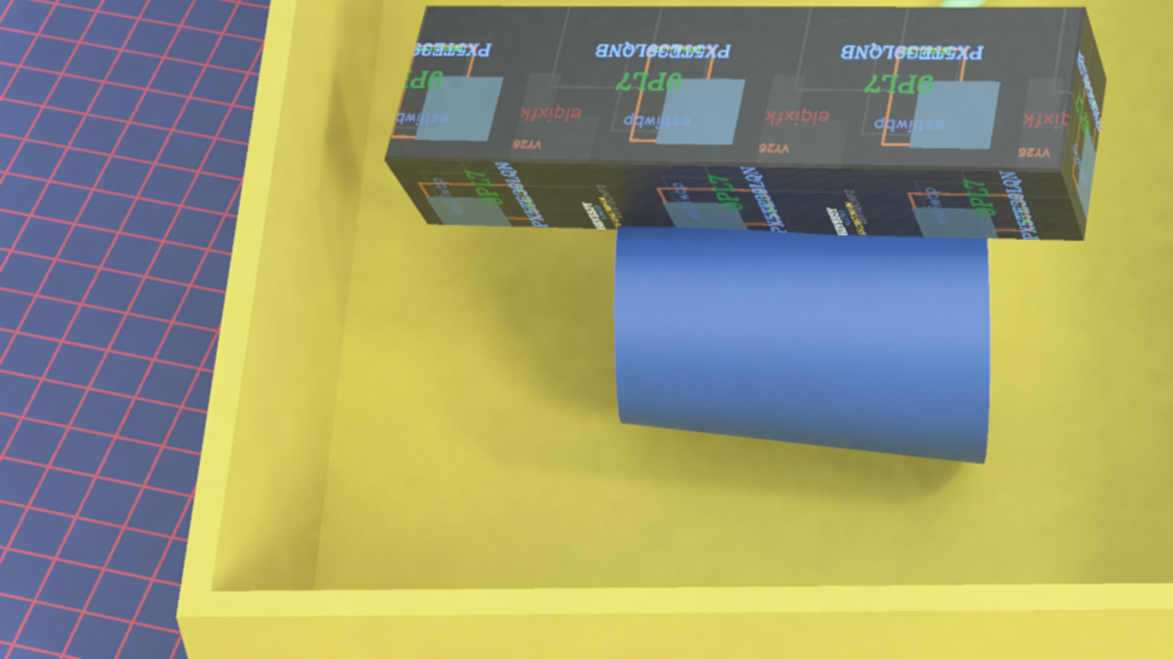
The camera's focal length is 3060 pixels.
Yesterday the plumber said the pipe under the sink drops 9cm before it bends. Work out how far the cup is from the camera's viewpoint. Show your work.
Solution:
Physical size ~ 5.6 cm
Opposite edges: (798, 443), (806, 233)
Size in pixels = sqrt((806 - 798)**2 + (443 - 233)**2) = 210 px
Depth = focal length * physical size / size in pixels = 3060 * 5.6 / 210 = 81.6 cm
